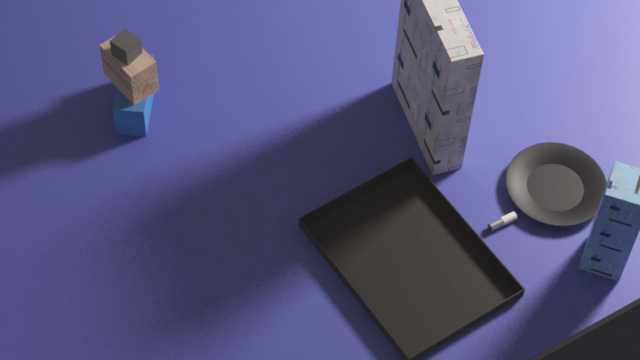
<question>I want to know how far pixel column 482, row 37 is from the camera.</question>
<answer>Roughly 8.3 feet</answer>
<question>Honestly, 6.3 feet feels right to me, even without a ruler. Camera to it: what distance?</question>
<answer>Roughly 8.3 feet</answer>
